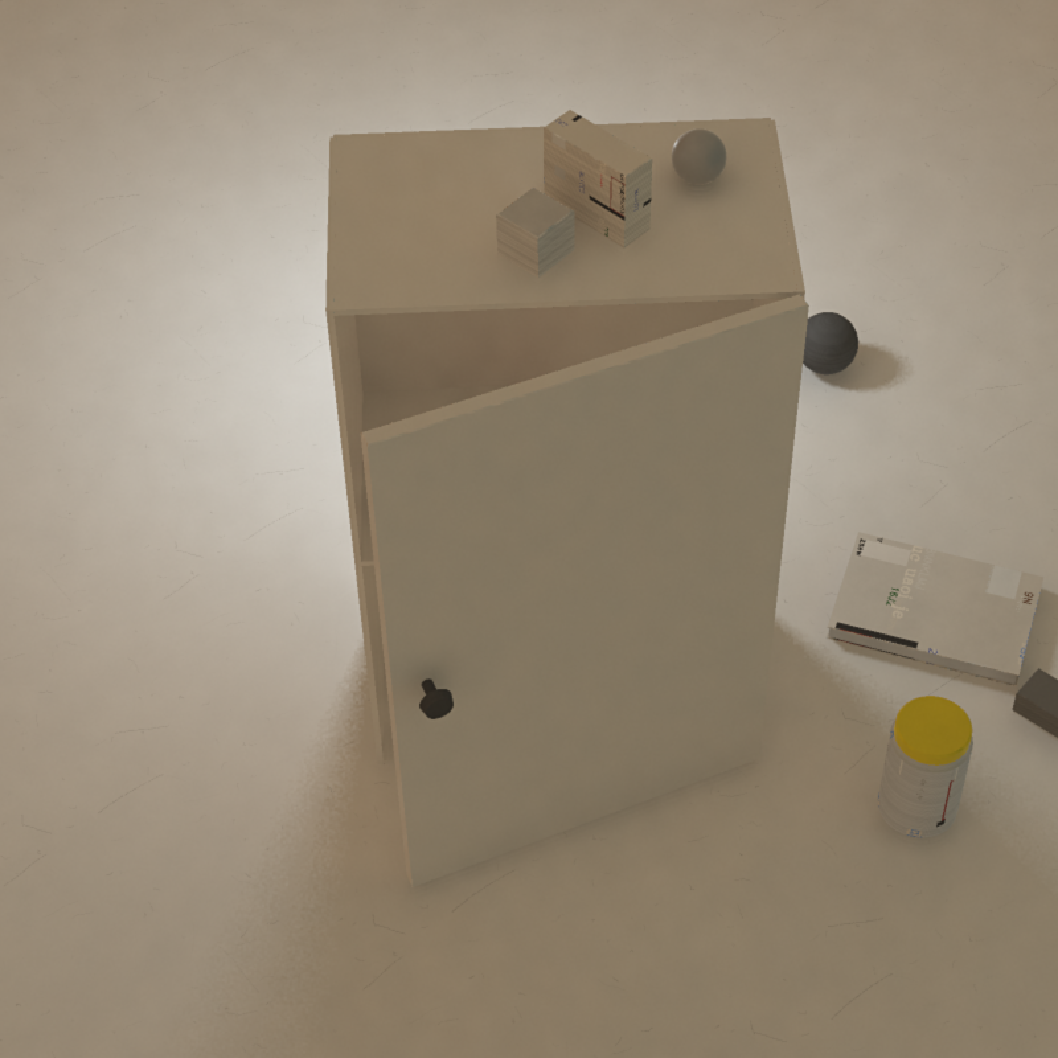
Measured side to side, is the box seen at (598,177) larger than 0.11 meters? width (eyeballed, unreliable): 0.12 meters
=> no
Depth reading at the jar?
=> roughly 1.95 meters
